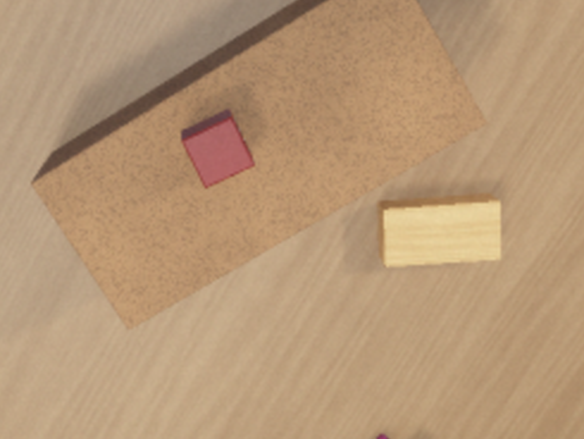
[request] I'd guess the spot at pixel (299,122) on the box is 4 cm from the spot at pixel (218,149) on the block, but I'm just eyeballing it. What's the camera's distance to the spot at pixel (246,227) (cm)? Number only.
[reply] 49.2
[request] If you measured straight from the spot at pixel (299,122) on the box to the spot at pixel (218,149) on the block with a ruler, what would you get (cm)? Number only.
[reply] 5
